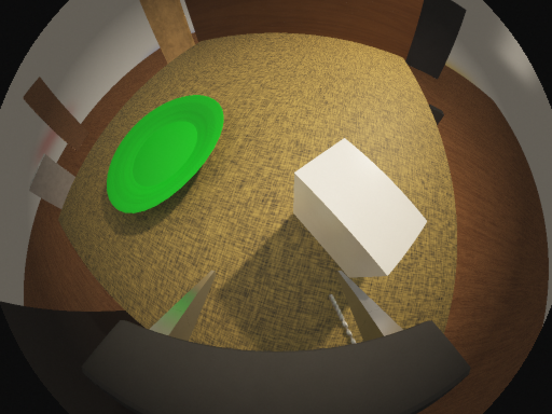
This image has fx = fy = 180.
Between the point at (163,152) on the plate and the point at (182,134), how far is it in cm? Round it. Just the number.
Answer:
4
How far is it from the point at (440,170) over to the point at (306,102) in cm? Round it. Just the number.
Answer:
23
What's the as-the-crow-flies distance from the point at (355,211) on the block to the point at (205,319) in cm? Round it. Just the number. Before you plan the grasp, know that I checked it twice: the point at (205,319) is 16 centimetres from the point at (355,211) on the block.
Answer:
16
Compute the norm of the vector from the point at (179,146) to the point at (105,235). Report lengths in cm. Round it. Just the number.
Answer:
18
